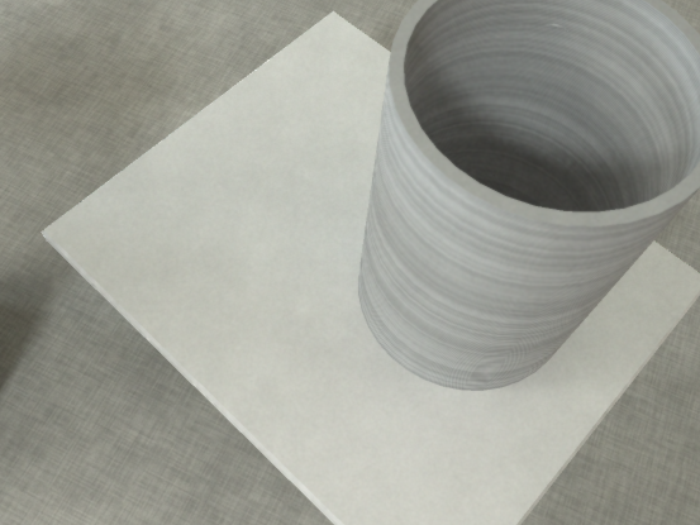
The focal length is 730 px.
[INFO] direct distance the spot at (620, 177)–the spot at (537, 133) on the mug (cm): 2.9
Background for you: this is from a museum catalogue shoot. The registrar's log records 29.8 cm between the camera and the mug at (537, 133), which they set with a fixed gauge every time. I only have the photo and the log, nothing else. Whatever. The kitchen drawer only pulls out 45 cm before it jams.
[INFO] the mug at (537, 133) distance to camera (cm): 29.8
